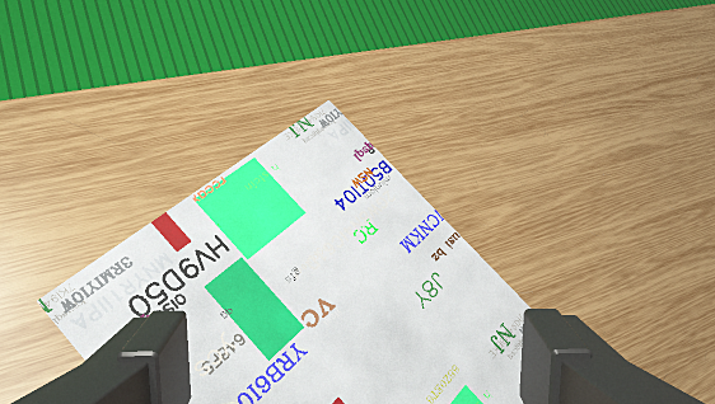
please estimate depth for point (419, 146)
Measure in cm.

40.9 centimetres

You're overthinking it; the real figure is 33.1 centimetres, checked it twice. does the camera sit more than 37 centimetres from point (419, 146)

nope

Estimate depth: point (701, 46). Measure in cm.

44.7 centimetres

